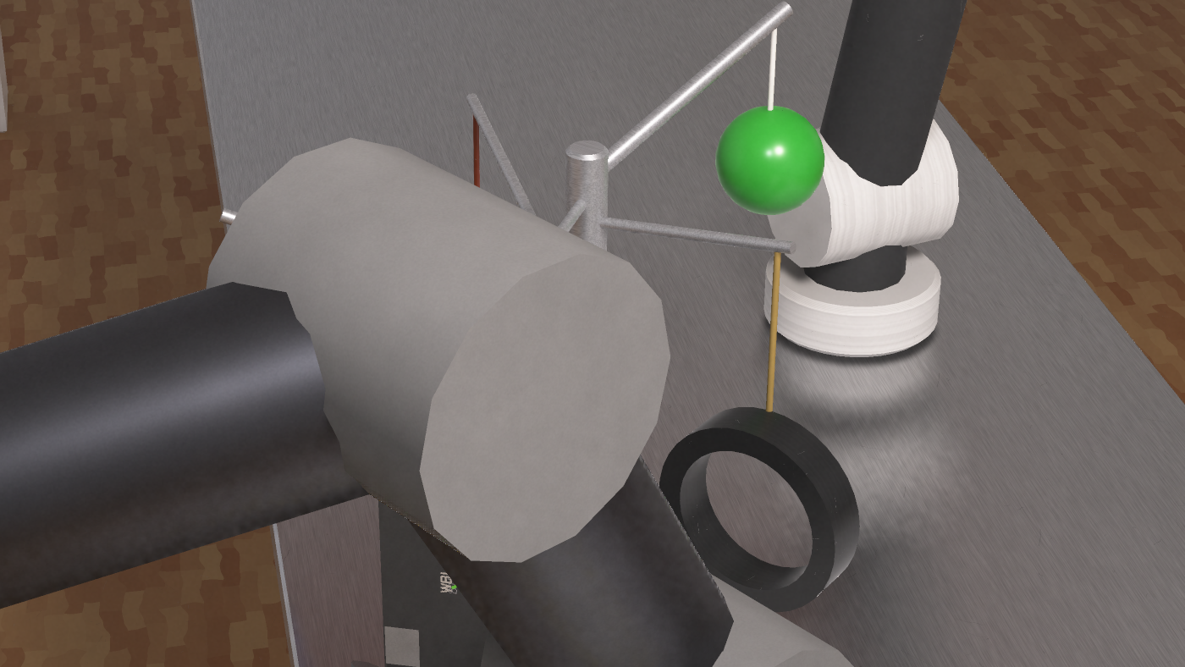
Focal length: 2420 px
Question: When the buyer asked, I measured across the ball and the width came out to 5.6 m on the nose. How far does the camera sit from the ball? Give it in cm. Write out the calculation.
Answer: 5.6 m can't be right, so I'll go by the picture.
Actual span: about 5.6 cm
Edge pixels: (715, 160), (823, 160)
Apparent span = 823 - 715 = 108 px
Distance from the camera = focal length * actual span / apparent span = 2420 * 5.6 / 108 = 125.5 cm
